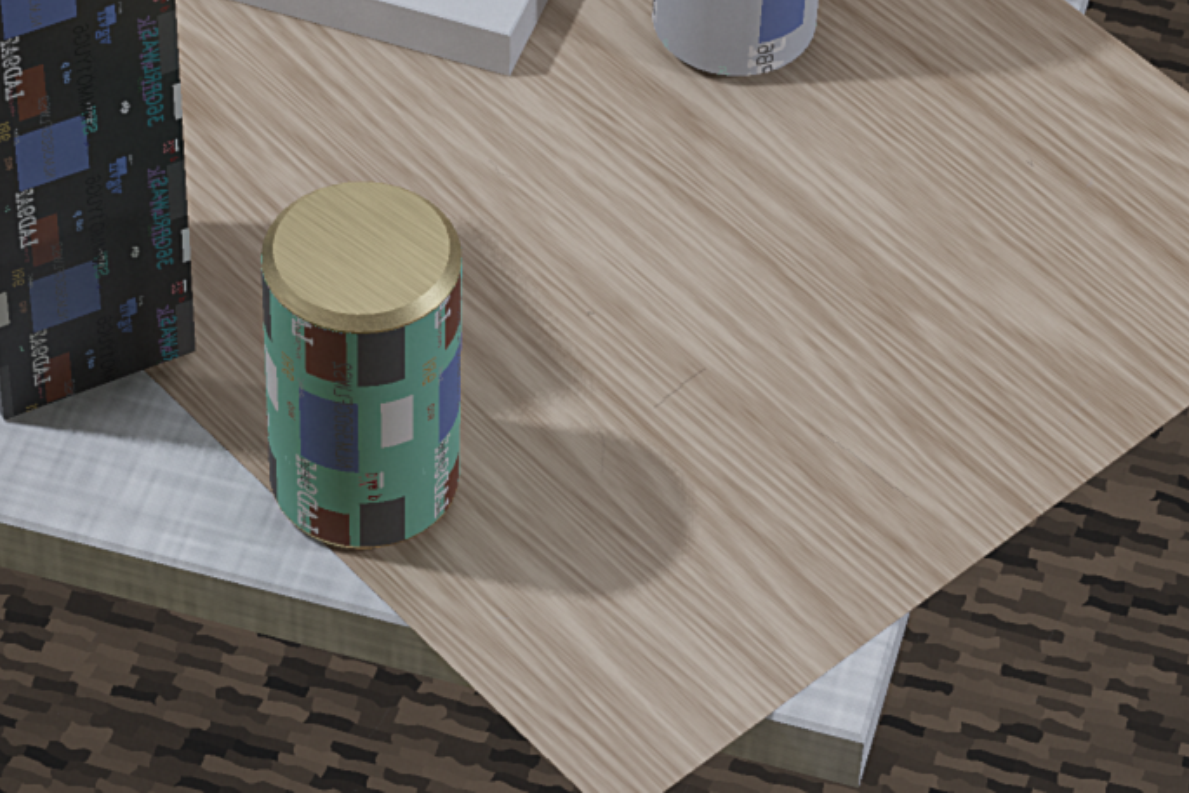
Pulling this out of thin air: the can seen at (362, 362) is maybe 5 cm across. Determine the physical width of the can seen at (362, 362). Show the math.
Depth ≈ 140.0 cm
Opposite edges: (266, 365), (459, 365)
Size in the image = 459 - 266 = 193 px
Focal length ≈ 4230 px
Physical size = depth × size in the image / focal length = 140.0 × 193 / 4230 = 6.4 cm
